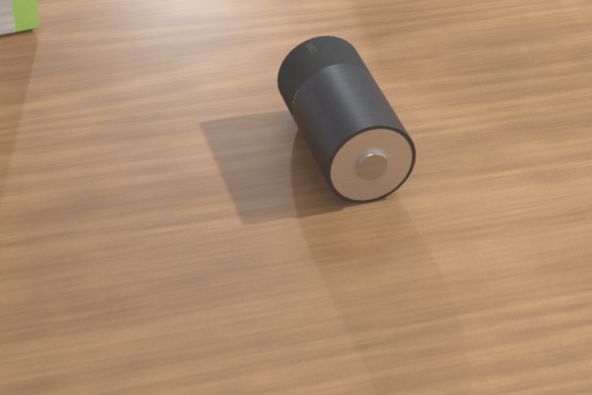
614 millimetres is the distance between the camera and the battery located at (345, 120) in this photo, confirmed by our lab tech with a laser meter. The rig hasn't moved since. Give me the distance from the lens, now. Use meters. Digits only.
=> 0.614
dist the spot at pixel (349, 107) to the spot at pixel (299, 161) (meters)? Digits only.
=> 0.047
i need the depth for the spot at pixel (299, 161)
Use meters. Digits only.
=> 0.656
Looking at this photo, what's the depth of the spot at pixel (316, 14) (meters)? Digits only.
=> 0.756
